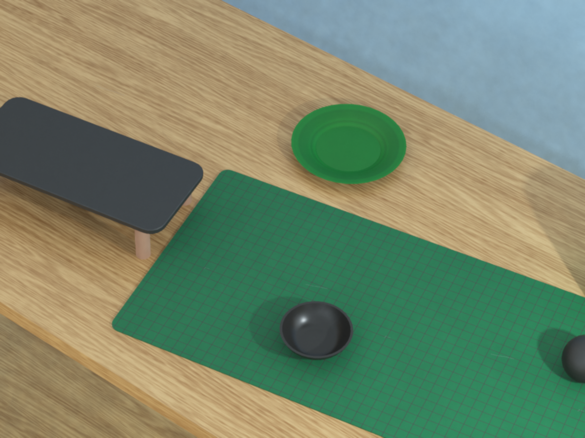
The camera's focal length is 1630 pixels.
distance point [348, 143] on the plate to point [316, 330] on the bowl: 0.33 m
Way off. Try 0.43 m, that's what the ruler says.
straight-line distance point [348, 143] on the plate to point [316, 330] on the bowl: 0.43 m
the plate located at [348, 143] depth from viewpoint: 2.86 m
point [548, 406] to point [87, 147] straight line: 0.87 m
